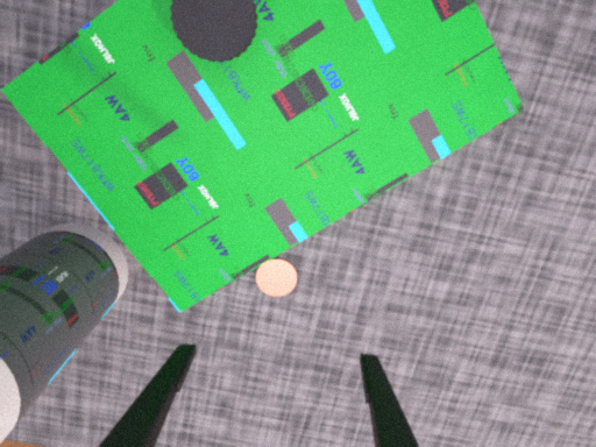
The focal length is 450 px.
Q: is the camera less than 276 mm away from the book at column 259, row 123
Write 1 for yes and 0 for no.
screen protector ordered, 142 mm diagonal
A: 1
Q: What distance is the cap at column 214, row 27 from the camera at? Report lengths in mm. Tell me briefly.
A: The depth of the cap at column 214, row 27 is 211 mm.
